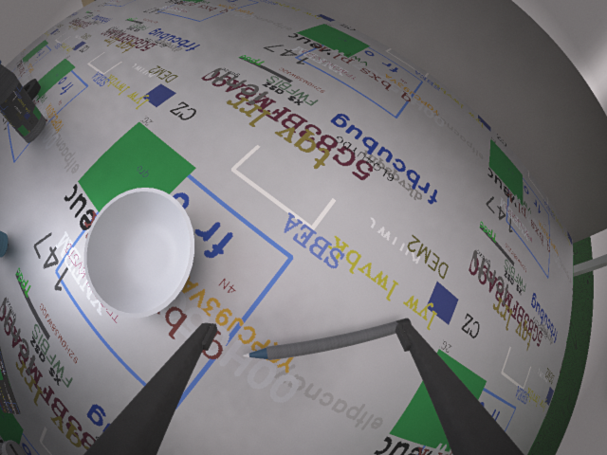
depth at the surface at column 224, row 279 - 6 in
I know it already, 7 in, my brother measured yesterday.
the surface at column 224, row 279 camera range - 7 in
